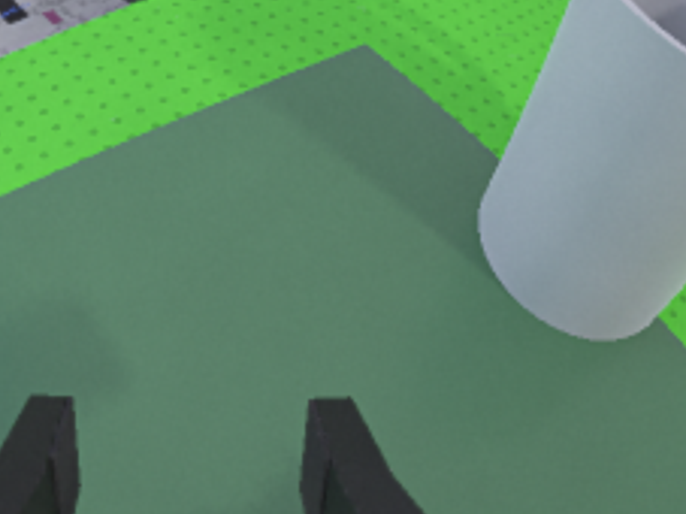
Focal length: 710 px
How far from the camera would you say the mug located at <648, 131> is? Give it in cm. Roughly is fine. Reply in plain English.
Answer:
It's 17 centimeters away.
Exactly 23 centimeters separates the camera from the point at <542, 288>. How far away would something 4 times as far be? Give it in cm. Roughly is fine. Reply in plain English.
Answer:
That would be 92 centimeters.
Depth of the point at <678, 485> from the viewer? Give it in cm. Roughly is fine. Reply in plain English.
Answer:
The depth is 21 centimeters.
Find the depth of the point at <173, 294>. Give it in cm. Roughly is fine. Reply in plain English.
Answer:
The depth is 22 centimeters.
